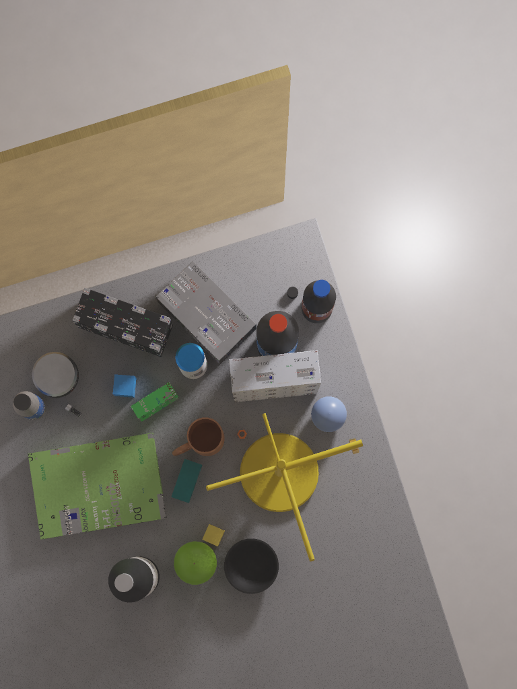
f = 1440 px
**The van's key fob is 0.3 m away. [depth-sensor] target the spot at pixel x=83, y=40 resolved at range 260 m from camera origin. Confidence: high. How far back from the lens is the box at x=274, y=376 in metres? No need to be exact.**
I'd estimate 2.5 m.

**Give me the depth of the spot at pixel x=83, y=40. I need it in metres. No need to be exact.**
260 m can't be right. It looks like about 3.6 m.

